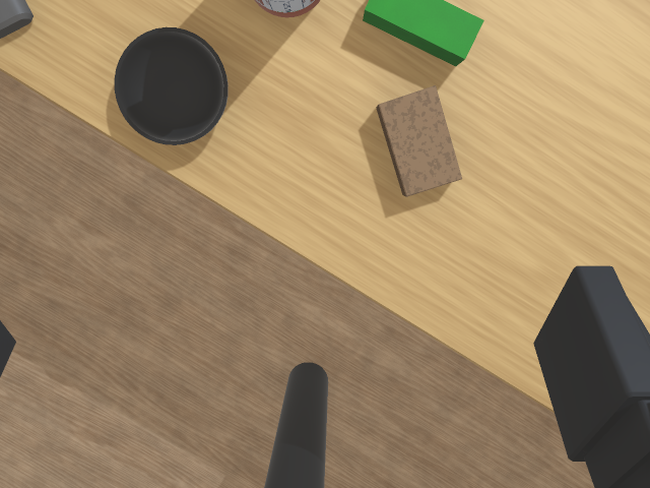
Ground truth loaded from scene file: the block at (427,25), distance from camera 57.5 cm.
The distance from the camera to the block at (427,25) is 57.5 cm.
